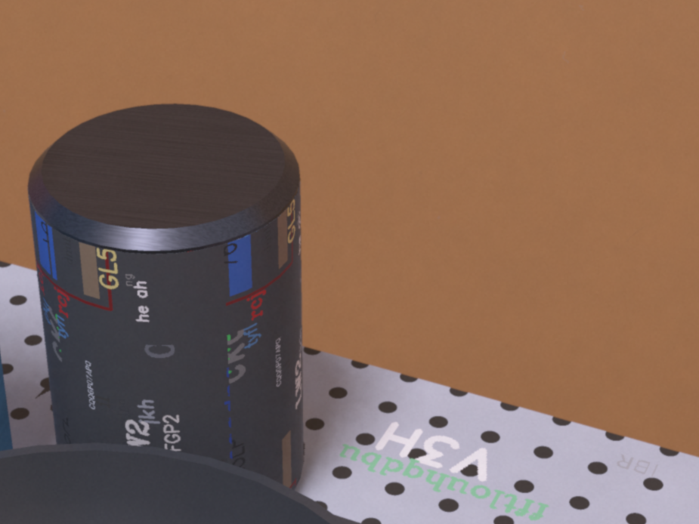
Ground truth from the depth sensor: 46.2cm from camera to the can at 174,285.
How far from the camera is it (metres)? The camera is 0.462 m from the can at 174,285.
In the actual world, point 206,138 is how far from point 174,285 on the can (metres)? Straight line: 0.052 m.
